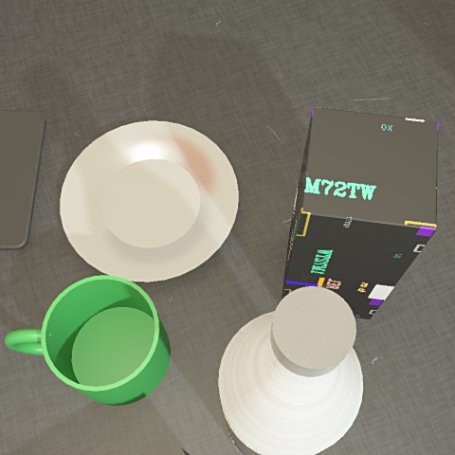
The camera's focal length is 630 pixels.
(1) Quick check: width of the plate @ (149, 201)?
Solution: approximately 0.158 meters
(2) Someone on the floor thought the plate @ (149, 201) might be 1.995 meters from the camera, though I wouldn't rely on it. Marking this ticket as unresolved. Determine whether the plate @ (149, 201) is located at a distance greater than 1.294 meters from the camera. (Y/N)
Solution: N
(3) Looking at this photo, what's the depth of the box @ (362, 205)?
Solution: approximately 0.356 meters
